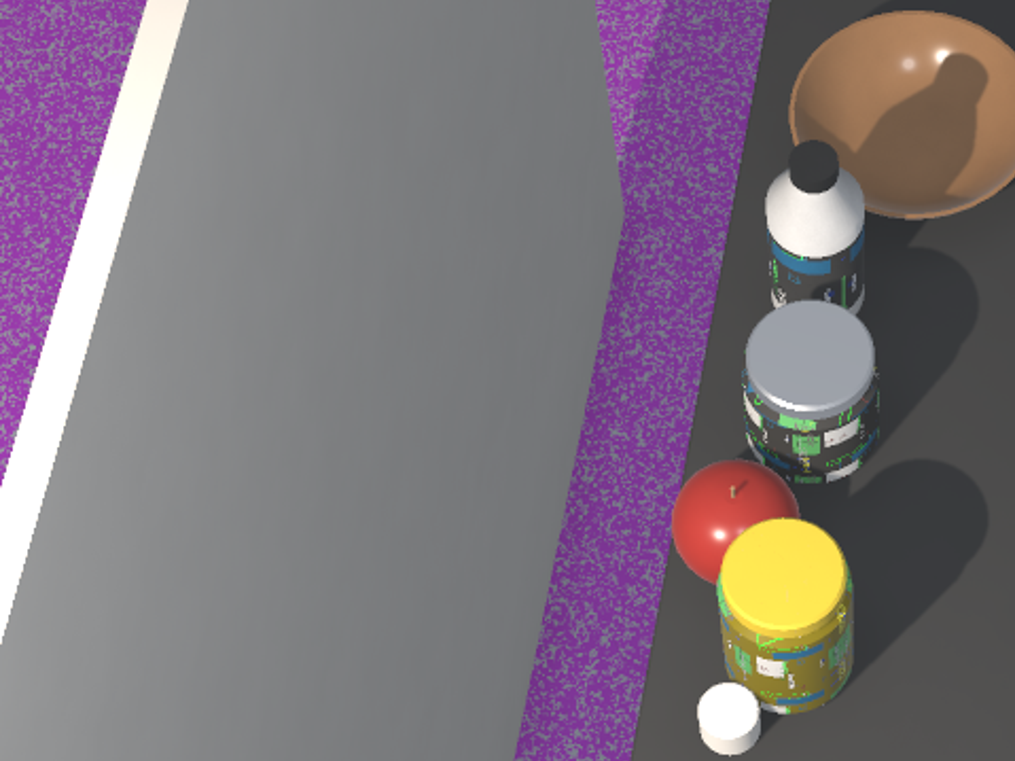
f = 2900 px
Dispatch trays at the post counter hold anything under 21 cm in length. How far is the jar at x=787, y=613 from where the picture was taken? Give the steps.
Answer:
True span: about 7.4 cm
Opposite edges: (720, 618), (849, 612)
Span in the image = sqrt((849 - 720)^2 + (618 - 612)^2) = 129 px
Depth = focal length * true span / span in the image = 2900 * 7.4 / 129 = 166.4 cm
